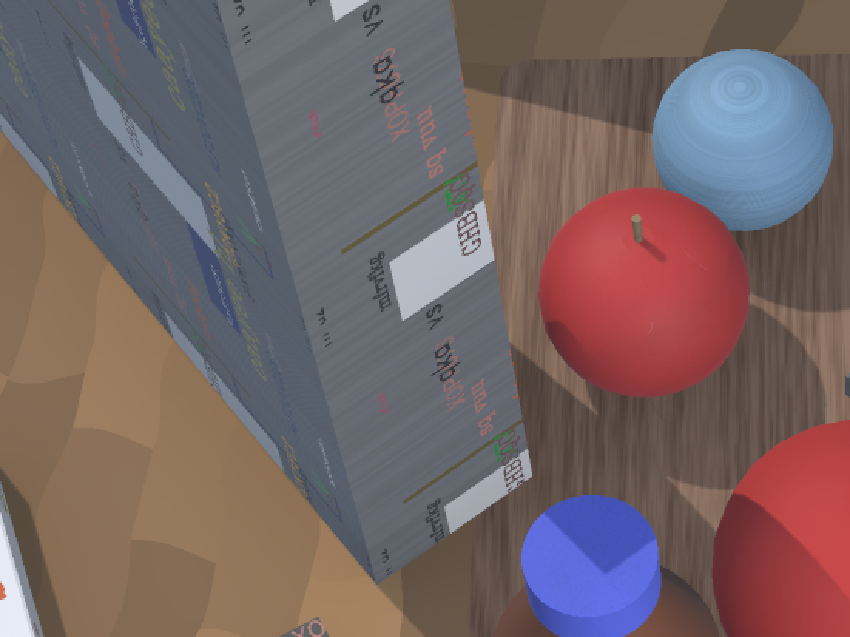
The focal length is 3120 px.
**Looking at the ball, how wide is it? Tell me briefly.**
The true width of the ball is 2.1 inches.

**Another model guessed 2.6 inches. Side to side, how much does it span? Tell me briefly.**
In reality, the ball is 2.1 inches wide.

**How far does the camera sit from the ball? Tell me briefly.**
The z-distance from the camera to the ball is 35 inches.

